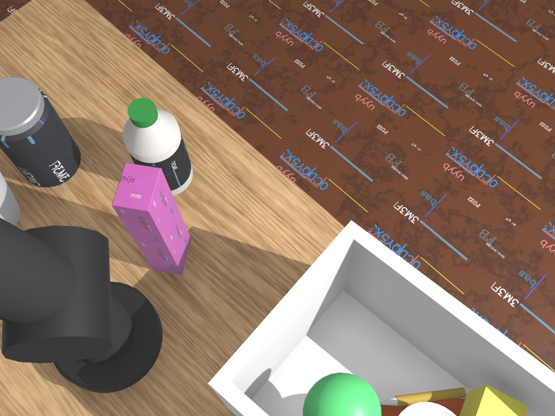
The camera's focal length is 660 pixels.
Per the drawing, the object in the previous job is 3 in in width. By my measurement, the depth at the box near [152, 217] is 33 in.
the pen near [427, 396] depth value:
34 in
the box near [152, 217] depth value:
33 in
